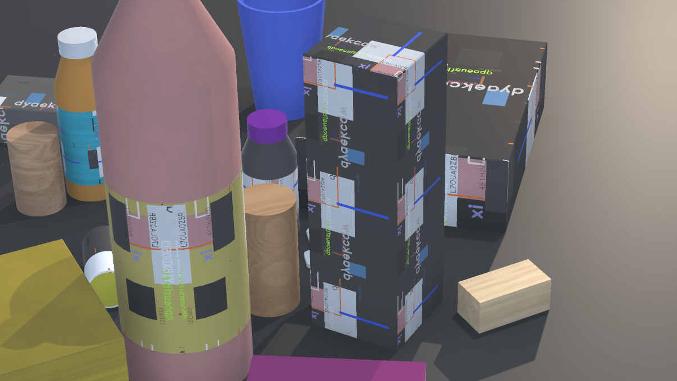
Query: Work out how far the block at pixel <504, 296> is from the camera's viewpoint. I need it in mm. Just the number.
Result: 1099
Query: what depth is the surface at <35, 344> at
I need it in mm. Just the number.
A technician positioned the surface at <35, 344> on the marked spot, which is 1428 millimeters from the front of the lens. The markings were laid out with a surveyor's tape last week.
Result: 1428
